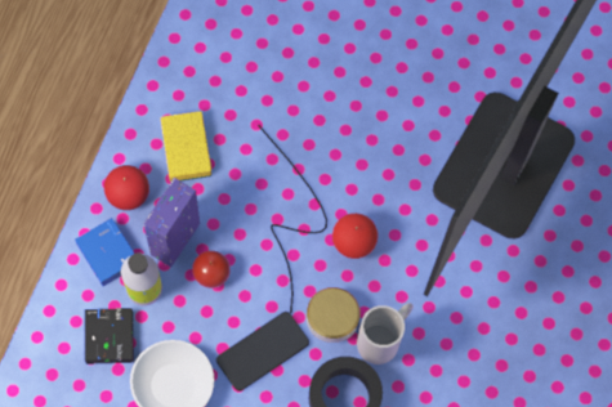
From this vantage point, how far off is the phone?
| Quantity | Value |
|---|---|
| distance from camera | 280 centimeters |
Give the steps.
Depth = 280.0 cm (as stated)
Answer: 280.0 cm
